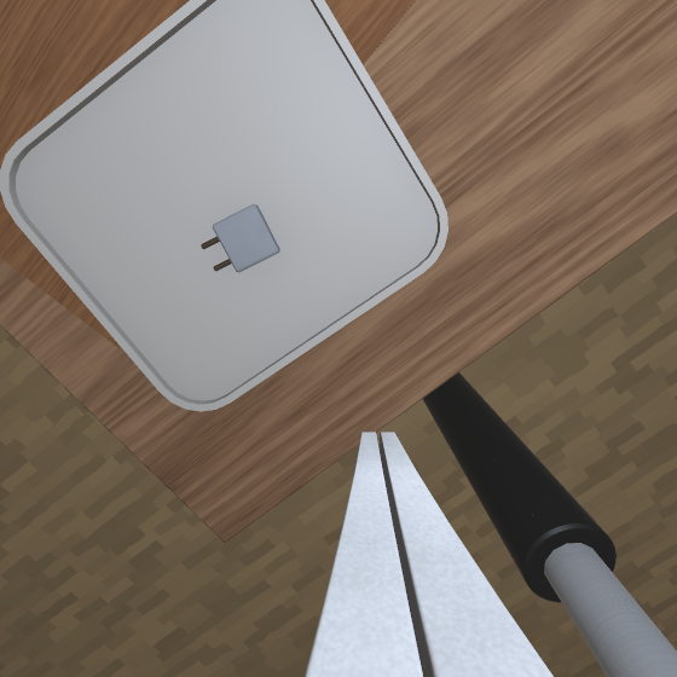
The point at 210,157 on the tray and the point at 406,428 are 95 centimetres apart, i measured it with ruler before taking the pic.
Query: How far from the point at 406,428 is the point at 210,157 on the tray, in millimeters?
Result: 950 mm.
